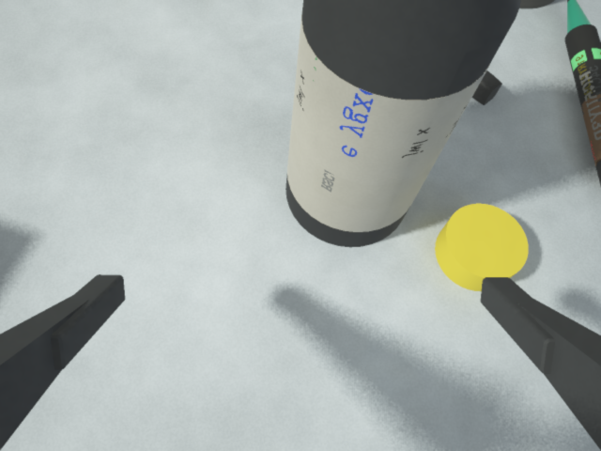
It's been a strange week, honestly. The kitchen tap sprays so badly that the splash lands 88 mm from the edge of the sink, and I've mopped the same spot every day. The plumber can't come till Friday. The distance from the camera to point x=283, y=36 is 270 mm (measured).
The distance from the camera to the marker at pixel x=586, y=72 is 257 mm.
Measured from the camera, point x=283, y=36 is 270 mm away.
